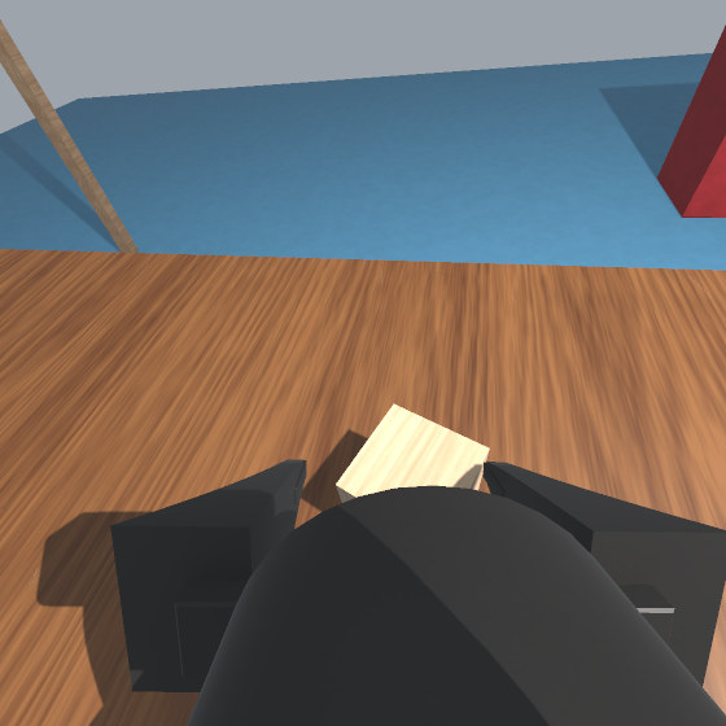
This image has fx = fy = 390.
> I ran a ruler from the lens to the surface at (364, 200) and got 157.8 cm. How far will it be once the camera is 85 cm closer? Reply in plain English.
That would be 72.8 cm.
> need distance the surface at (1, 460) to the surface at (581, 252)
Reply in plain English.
137.8 cm
